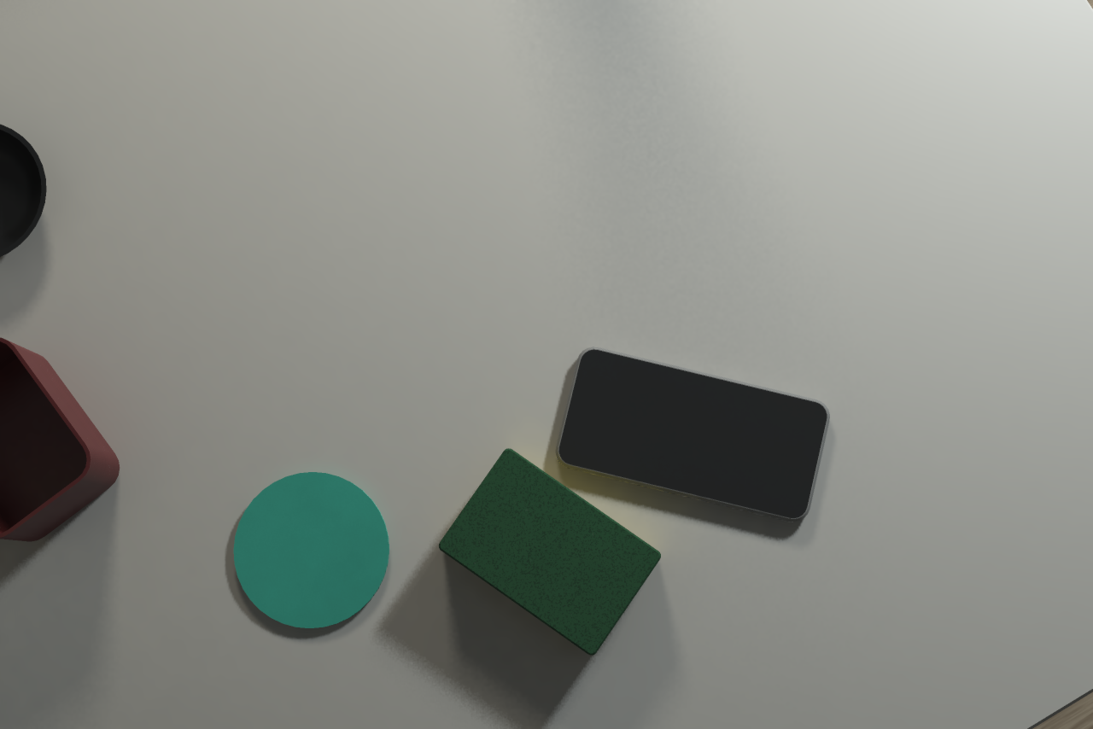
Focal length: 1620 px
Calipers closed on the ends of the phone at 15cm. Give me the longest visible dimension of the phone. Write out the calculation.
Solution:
Actual size = 15.0 cm (given)
Answer: 15.0 cm
